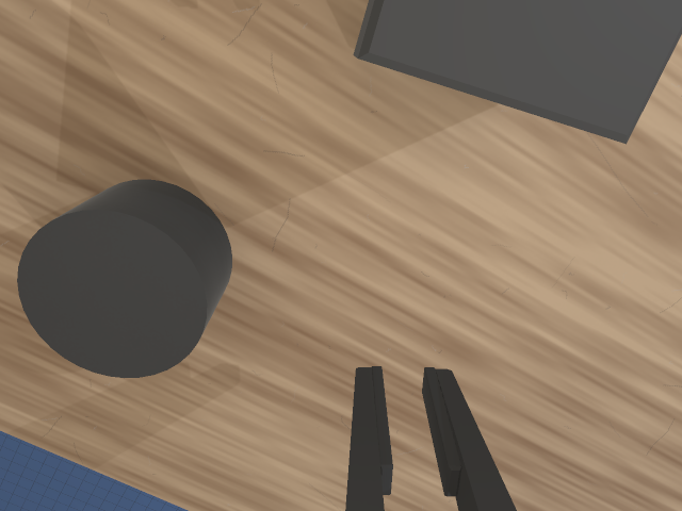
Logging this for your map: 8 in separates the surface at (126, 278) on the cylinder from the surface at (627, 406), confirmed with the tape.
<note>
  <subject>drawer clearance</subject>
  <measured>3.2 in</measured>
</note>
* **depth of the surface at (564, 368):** 8 in
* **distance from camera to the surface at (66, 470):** 67 in
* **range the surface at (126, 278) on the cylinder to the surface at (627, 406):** 8 in
